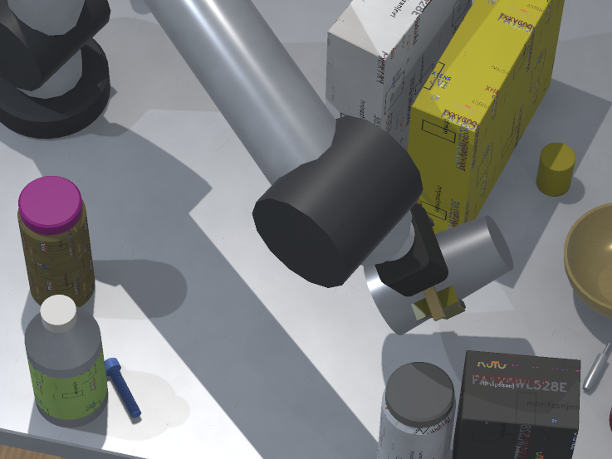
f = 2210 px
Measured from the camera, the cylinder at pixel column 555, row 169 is 207cm away.
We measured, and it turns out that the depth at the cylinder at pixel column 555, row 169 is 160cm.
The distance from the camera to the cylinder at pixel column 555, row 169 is 160cm.
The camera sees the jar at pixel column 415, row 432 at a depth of 140cm.
